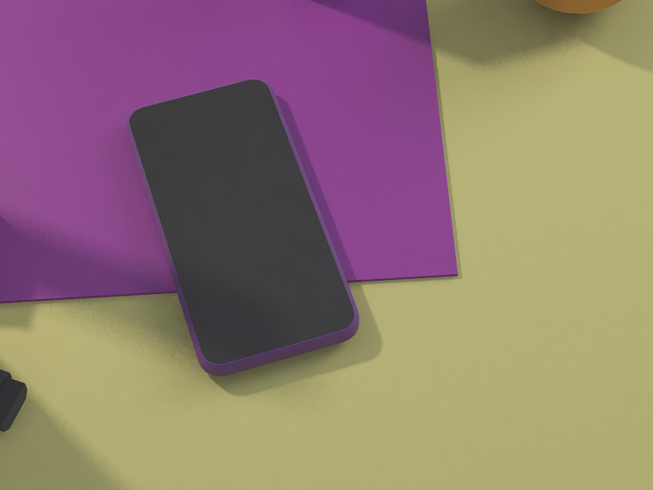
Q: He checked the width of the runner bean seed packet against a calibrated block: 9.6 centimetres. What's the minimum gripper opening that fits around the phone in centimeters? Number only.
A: 6.8
